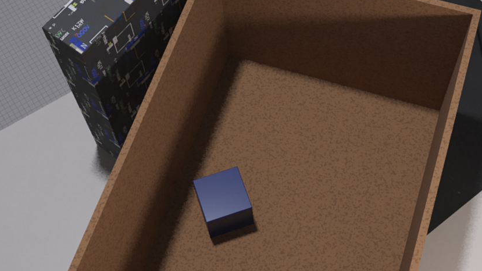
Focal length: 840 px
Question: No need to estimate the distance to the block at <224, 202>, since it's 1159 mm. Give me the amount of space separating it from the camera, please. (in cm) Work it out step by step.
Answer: Distance ≈ 115.9 cm (given)
So the depth is 115.9 cm.
